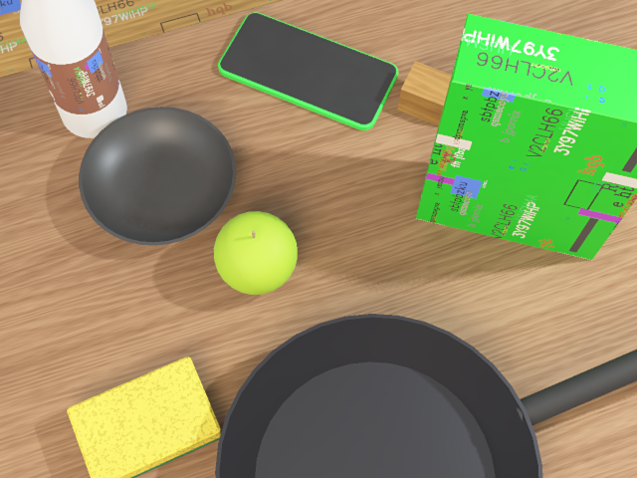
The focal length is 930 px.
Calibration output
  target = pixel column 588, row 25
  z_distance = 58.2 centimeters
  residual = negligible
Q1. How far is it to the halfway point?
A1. 29.1 centimeters

